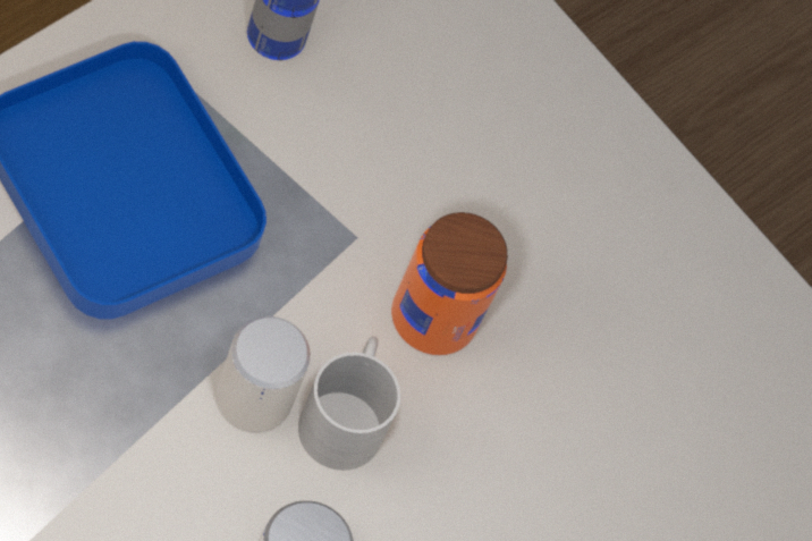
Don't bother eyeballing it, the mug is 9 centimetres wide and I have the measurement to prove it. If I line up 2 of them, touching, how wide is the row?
18 centimetres
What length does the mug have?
13 centimetres
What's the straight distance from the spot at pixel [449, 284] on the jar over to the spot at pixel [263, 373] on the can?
21 centimetres
